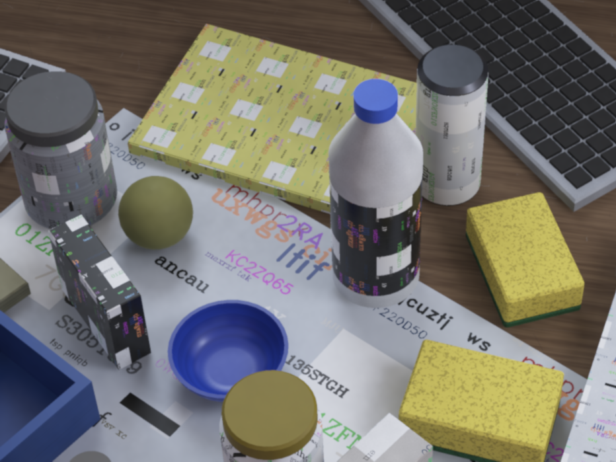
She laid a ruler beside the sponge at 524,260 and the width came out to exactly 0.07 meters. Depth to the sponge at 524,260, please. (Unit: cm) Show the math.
True span = 7.0 cm (from the question)
Edge pixels: (482, 276), (564, 242)
Span in pixels = sqrt((564 - 482)**2 + (276 - 242)**2) = 89 px
Focal length ~ 1650 px
Depth = focal length * true span / span in pixels = 1650 * 7.0 / 89 = 129.8 cm
